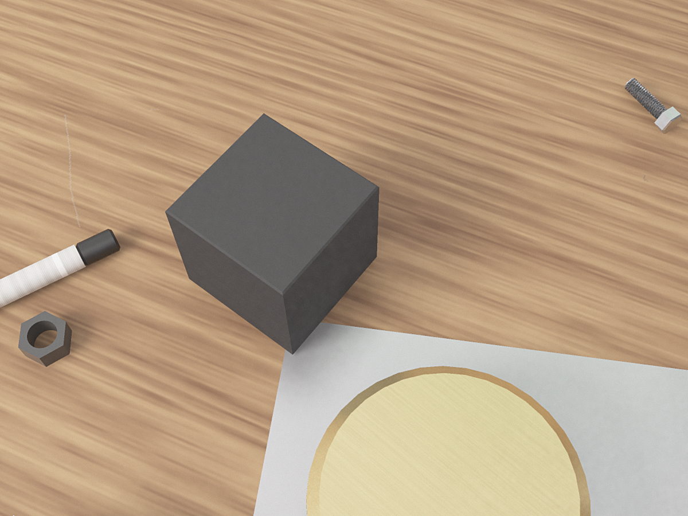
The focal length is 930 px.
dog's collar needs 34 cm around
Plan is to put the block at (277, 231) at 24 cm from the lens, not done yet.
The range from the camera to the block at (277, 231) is 30 cm.
